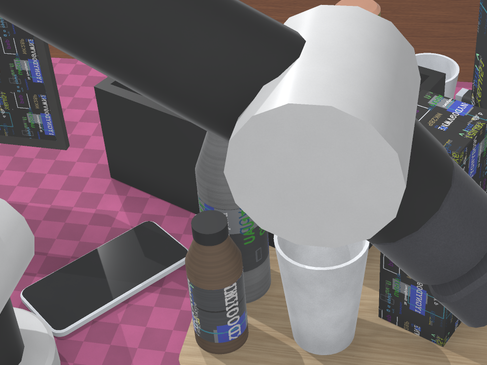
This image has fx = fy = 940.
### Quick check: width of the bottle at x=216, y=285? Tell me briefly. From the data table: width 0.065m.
Based on your figure, 0.065m.

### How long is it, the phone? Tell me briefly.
0.212m end to end.

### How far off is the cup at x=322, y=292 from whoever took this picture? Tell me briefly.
It's 1.052m away.

